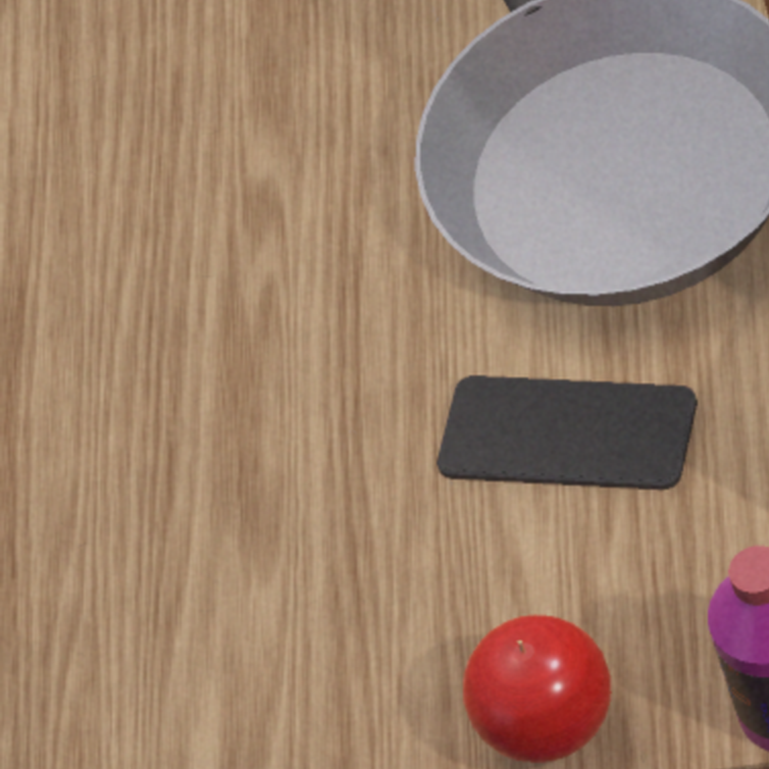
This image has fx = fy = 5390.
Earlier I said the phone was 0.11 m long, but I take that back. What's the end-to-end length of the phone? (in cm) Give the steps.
Distance ≈ 312.6 cm
Edge pixels: (445, 426), (687, 438)
Apparent size = √((687 − 445)² + (438 − 426)²) = 242 px
Actual size = distance × apparent size ÷ focal length = 312.6 × 242 ÷ 5390 = 14.0 cm
